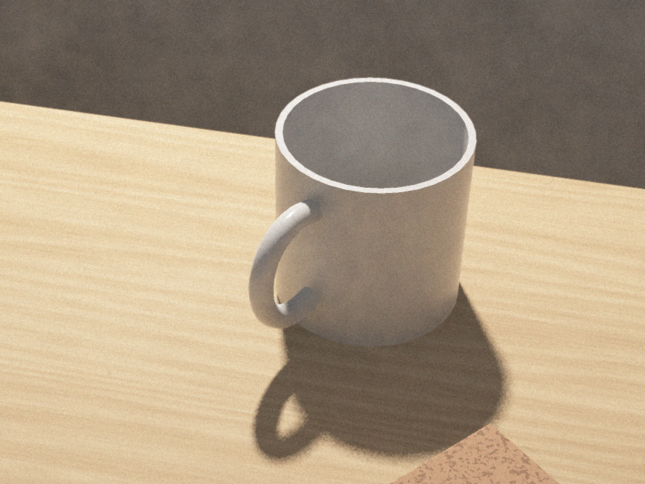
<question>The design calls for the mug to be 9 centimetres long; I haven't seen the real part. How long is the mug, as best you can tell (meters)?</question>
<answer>0.116 metres</answer>
